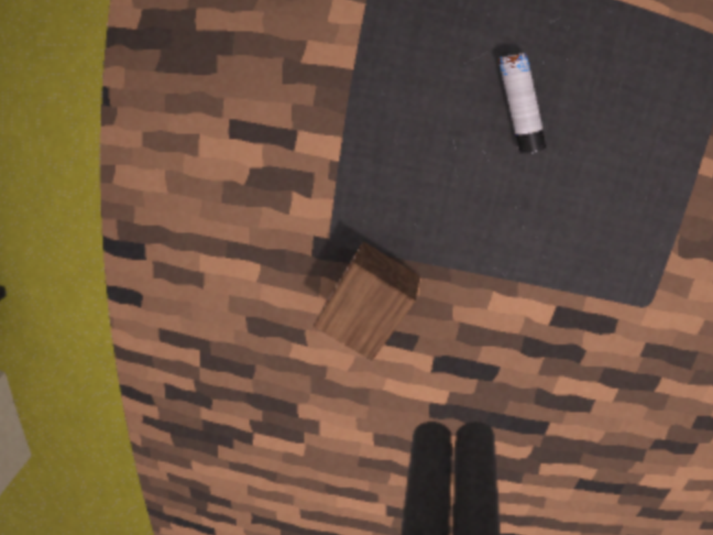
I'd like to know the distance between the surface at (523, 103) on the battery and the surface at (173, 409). Approximately 41.9 cm
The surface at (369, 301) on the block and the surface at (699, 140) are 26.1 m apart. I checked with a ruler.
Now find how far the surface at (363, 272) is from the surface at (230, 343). Approximately 16.4 cm
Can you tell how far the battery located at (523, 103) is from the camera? Approximately 31.8 cm
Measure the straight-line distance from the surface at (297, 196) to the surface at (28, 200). Approximately 160.5 cm
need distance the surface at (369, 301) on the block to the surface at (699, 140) I think there's been a mix-up: it looks like 26.1 cm, not 26.1 m.
